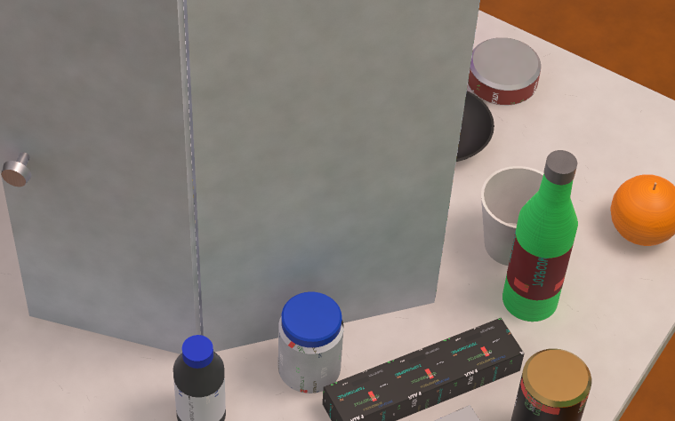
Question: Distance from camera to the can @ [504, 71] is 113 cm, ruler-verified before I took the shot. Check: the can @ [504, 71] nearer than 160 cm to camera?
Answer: yes

